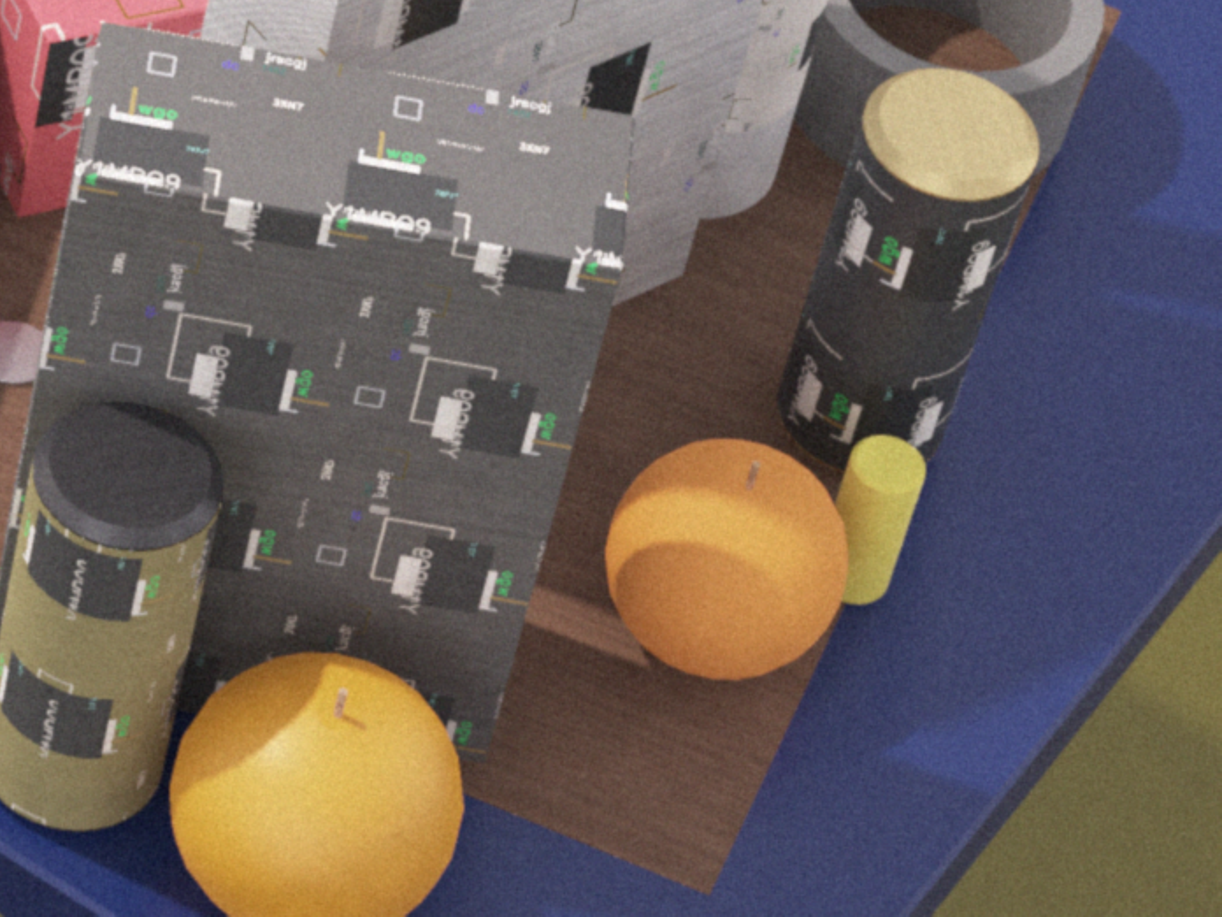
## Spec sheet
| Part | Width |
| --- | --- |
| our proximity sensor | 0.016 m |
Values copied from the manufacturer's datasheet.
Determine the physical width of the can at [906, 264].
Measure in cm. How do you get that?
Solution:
Distance ≈ 199.3 cm
Endpoints: (823, 245), (989, 301)
Span in the image = sqrt((989 - 823)^2 + (301 - 245)^2) = 175 px
Focal length ≈ 6660 px
Real span = distance * span in the image / focal length = 199.3 * 175 / 6660 = 5.2 cm
